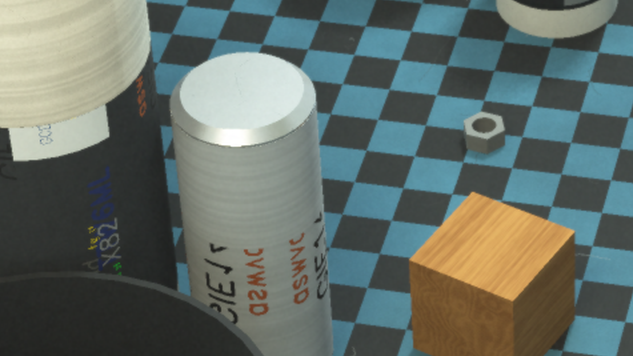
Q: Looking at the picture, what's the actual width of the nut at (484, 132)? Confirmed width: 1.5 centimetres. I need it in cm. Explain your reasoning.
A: Physical size ≈ 1.5 cm (your figure)
No estimate is needed, so the answer is 1.5 cm.
